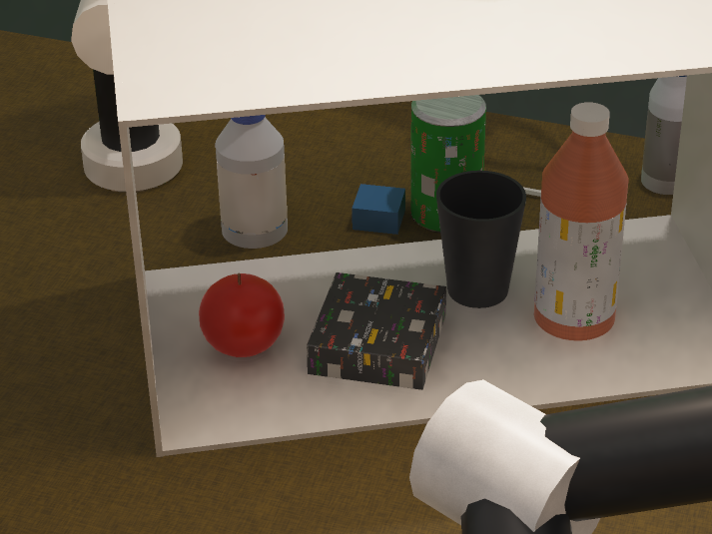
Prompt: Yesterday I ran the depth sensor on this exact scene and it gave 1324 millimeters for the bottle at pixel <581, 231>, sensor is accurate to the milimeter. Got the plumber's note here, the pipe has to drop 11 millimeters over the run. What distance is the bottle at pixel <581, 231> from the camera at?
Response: 1324 millimeters

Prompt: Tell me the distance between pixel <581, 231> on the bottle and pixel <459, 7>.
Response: 211 millimeters

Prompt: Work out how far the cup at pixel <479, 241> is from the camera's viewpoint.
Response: 1375 millimeters

